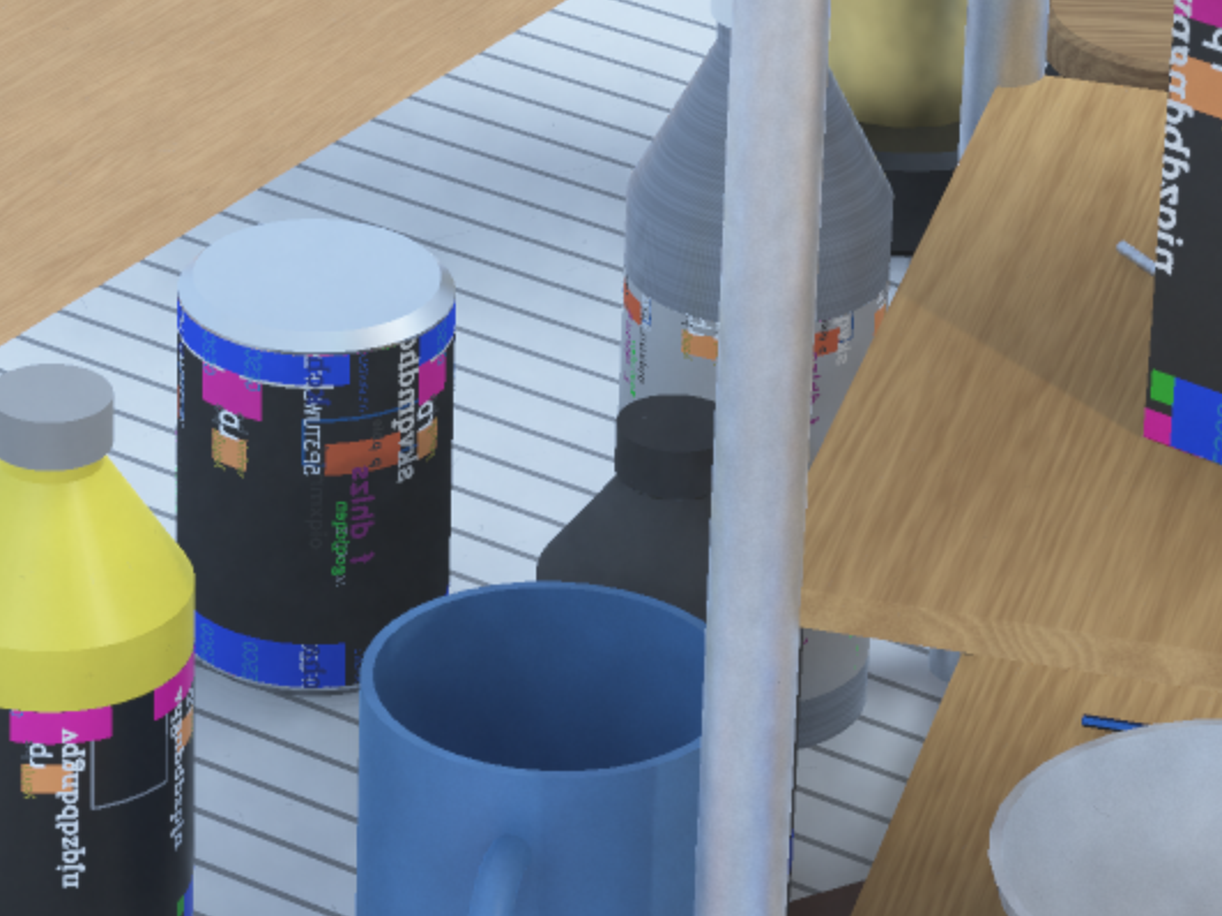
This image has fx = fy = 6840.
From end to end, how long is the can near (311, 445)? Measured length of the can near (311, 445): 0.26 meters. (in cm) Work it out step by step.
Physical size = 26.0 cm (from the question)
No estimate is needed, so the answer is 26.0 cm.
